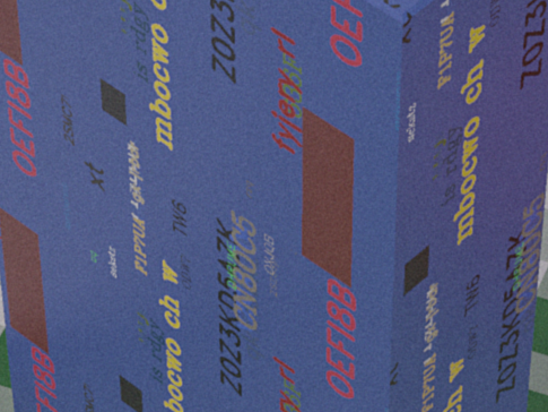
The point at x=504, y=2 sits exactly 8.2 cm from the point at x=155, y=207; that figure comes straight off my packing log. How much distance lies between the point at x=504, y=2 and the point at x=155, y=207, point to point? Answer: It's 8.2 cm, as stated.
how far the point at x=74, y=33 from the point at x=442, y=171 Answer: I get 6.8 cm.
